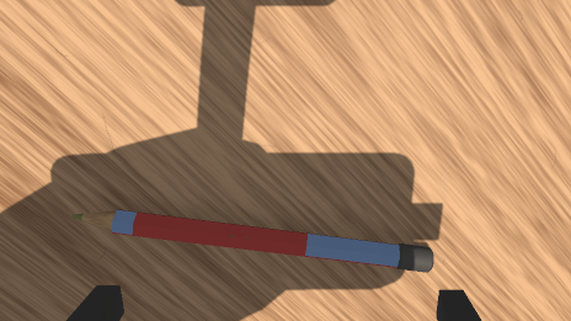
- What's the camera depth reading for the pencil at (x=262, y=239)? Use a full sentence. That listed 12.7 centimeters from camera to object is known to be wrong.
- The camera is separated from the pencil at (x=262, y=239) by 16.5 centimeters.
